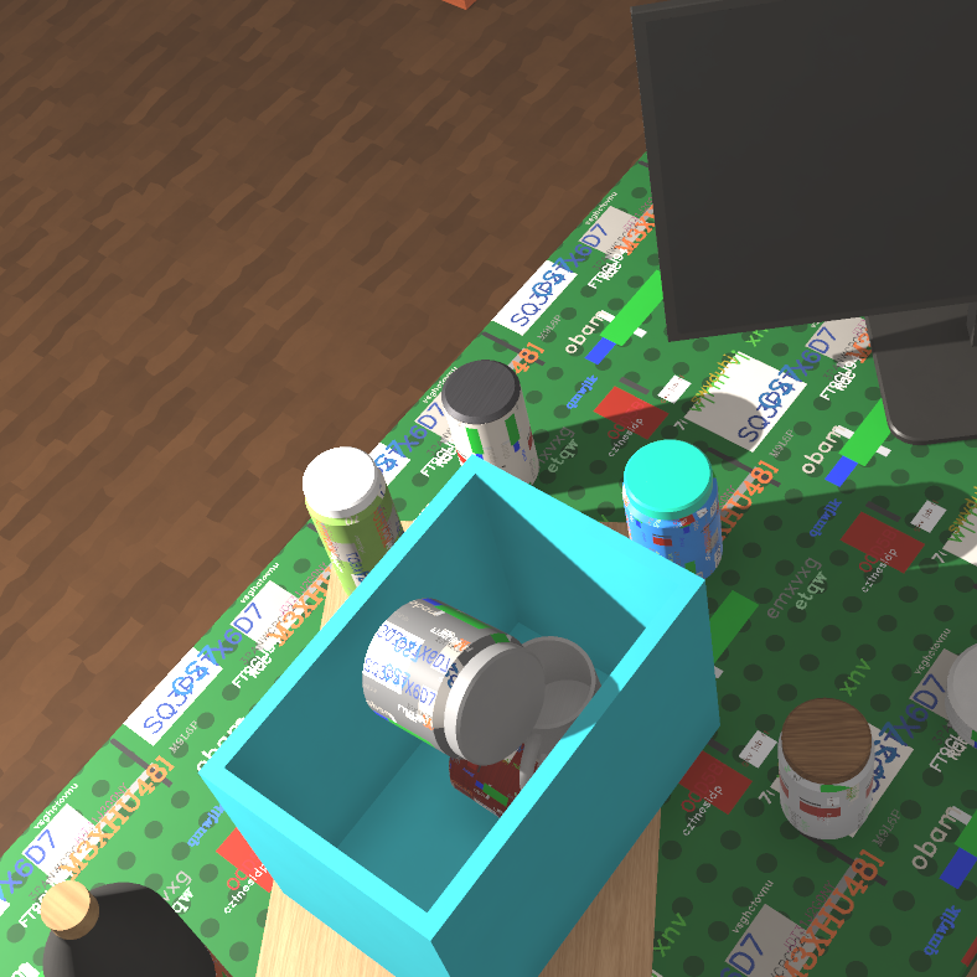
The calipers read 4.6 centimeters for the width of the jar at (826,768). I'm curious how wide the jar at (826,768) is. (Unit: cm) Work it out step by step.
Real span: about 4.6 cm, as given
So the width is 4.6 cm.
